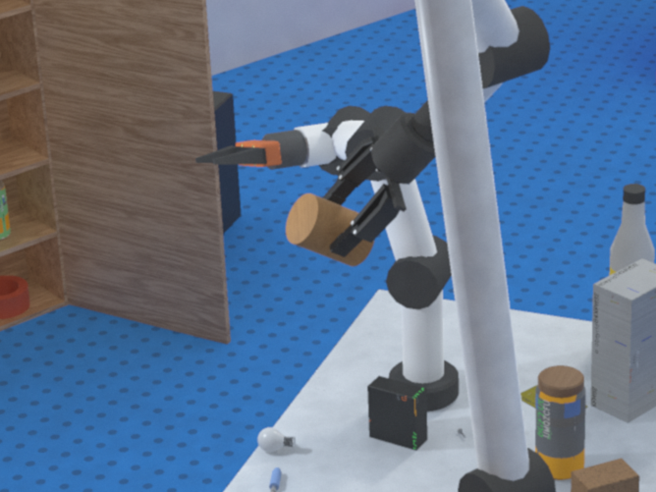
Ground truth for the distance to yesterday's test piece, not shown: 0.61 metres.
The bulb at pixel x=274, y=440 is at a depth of 2.66 metres.
